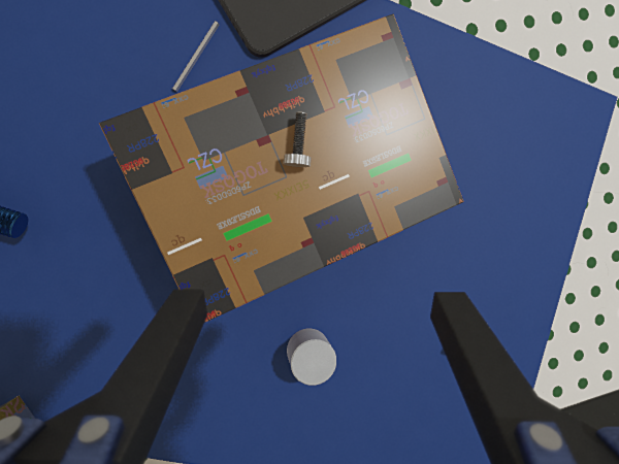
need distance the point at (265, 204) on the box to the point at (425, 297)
About 6 in.
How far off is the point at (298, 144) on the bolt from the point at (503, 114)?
About 8 in.
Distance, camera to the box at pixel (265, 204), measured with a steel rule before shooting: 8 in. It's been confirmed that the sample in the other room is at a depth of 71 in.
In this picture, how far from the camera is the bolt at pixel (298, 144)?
About 8 in.
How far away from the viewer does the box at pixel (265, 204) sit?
8 in.
